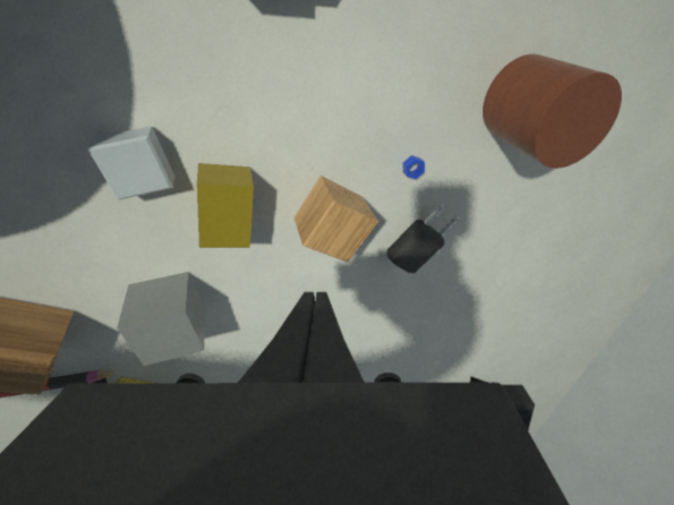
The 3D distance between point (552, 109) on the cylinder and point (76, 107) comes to 23.5 cm.
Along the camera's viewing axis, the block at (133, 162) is 18.3 cm out.
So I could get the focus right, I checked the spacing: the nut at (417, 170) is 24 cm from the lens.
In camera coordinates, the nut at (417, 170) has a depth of 24 cm.
